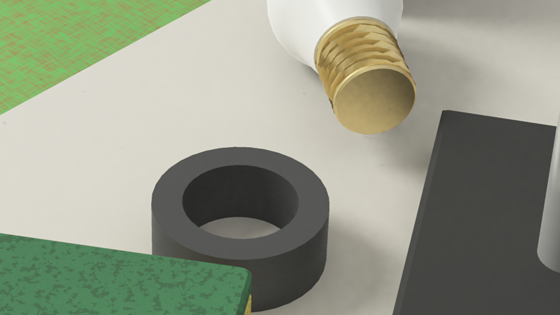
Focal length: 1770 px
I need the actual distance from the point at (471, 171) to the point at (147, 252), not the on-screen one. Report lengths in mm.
94 mm
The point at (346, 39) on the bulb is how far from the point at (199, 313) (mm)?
132 mm
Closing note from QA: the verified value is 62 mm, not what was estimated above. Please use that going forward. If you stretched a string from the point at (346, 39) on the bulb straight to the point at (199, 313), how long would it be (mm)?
62 mm
